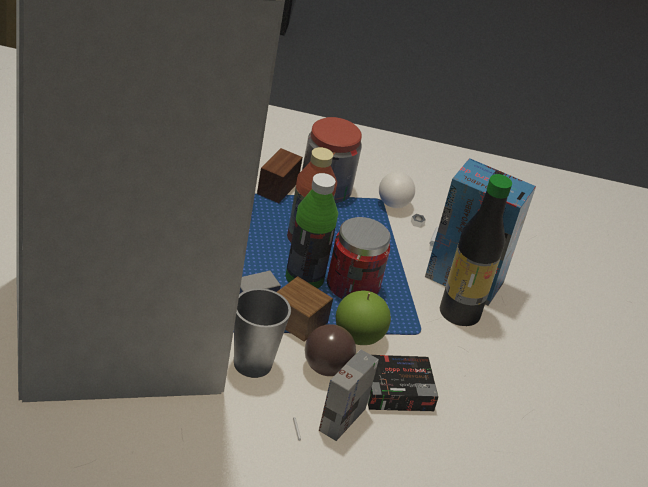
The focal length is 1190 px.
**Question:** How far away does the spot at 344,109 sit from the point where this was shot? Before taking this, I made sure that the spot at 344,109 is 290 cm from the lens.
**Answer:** 290 cm

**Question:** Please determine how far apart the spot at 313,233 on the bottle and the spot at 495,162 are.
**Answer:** About 41.8 cm

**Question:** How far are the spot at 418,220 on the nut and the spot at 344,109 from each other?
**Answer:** About 145.5 cm

